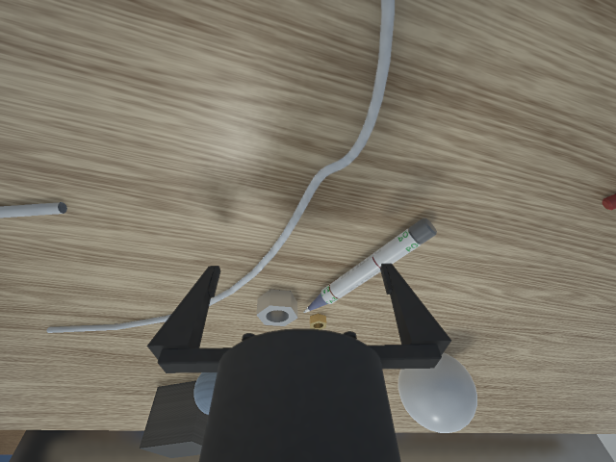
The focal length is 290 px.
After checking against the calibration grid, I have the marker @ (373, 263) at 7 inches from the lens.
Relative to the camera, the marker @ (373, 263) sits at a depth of 7 inches.
